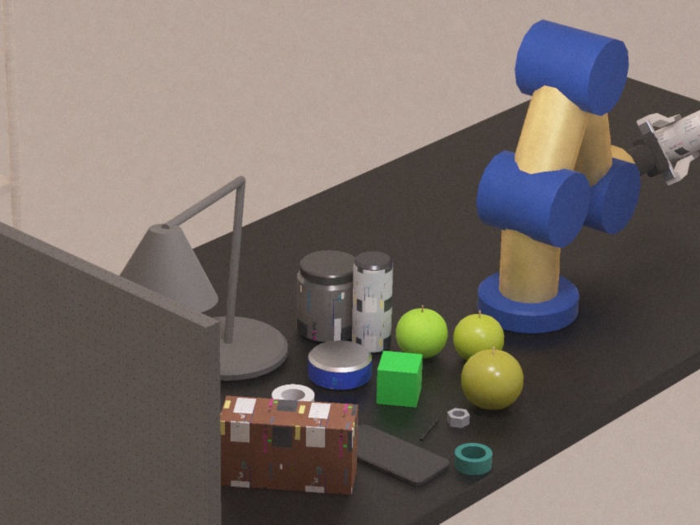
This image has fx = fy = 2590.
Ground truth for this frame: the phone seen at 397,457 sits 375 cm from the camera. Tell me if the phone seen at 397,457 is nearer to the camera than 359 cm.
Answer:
no
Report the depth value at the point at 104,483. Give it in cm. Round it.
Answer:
approximately 337 cm
